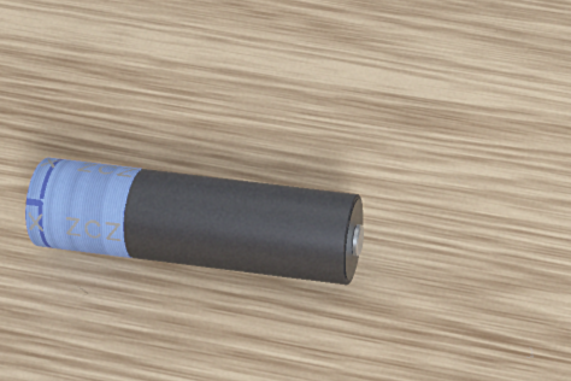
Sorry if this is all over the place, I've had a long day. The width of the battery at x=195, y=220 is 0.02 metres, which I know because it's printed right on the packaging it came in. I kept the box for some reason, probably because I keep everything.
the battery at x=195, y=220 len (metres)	0.08
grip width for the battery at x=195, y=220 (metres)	0.02
